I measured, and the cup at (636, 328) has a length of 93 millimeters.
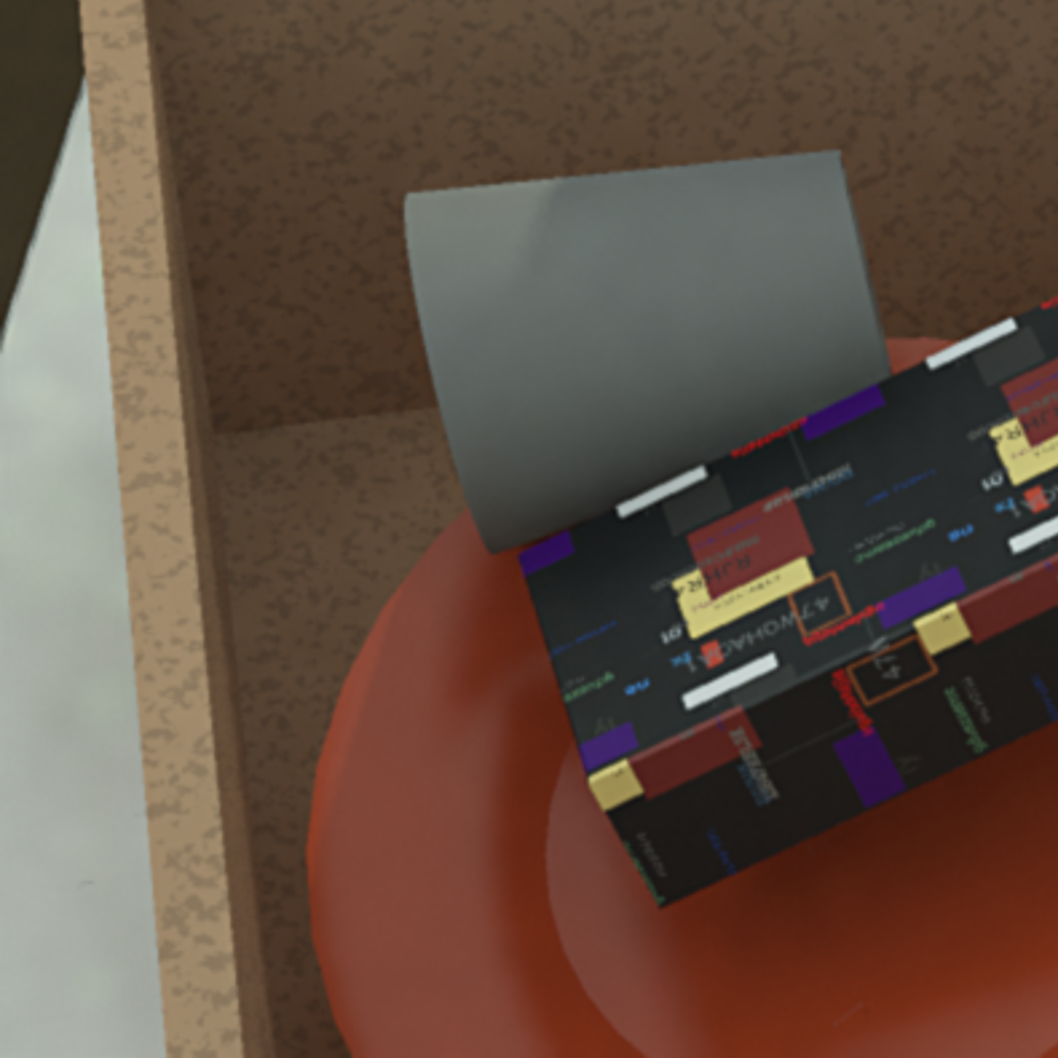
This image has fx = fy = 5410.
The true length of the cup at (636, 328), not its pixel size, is 93 millimeters.
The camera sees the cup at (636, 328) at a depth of 1129 millimeters.
